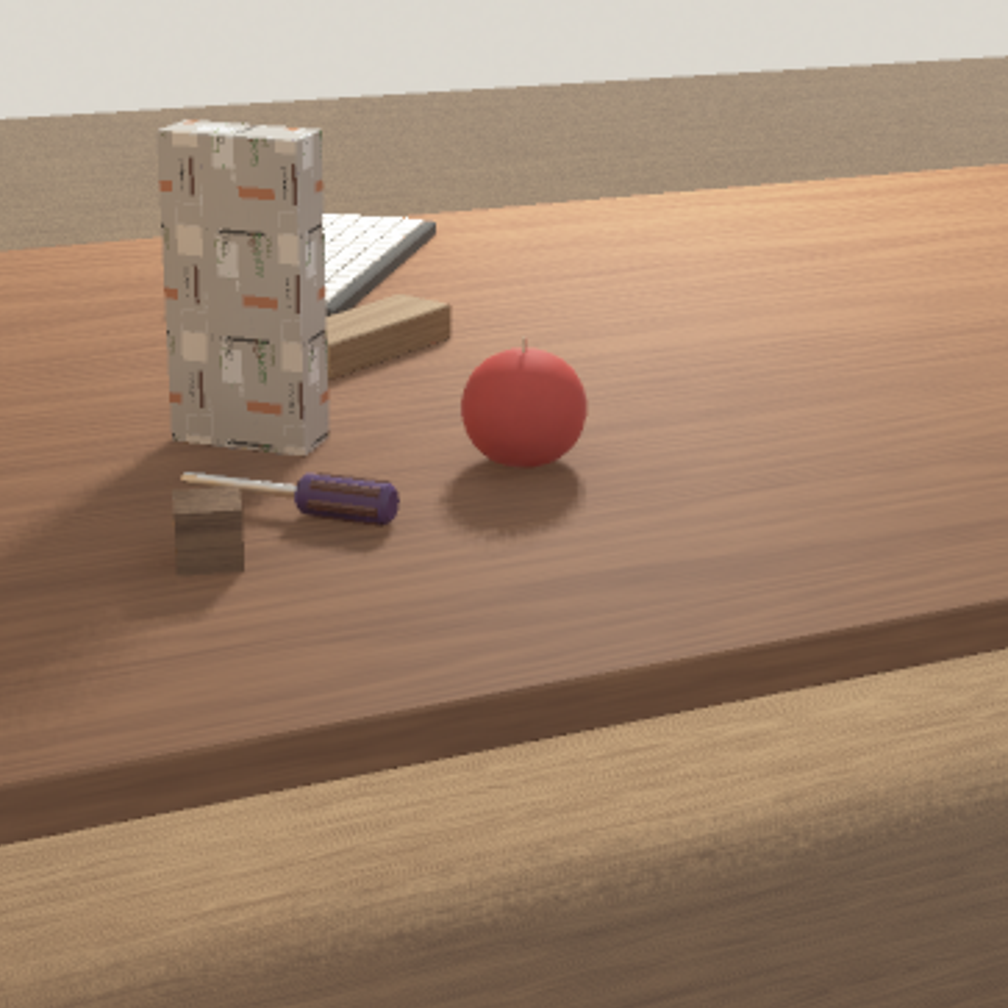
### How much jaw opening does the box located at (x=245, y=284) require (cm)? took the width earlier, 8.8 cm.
8.8 cm

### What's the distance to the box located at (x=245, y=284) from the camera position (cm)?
114.1 cm

